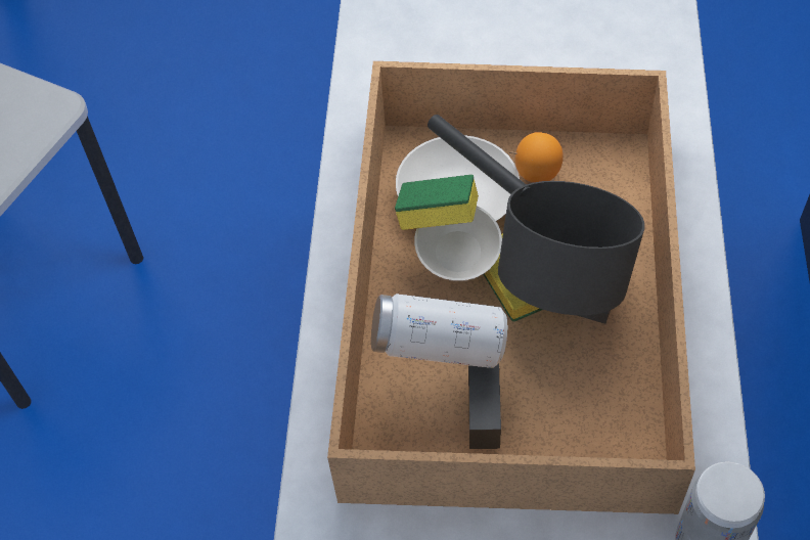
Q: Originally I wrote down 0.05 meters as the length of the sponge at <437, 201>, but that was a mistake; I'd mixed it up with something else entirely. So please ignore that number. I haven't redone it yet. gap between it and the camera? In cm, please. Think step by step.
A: Actual size ≈ 10.5 cm
Endpoints: (394, 207), (478, 197)
Size in pixels = √((478 − 394)² + (207 − 197)²) = 85 px
Focal length ≈ 1160 px
Distance from the camera = focal length × actual size / size in pixels = 1160 × 10.5 / 85 = 143.3 cm
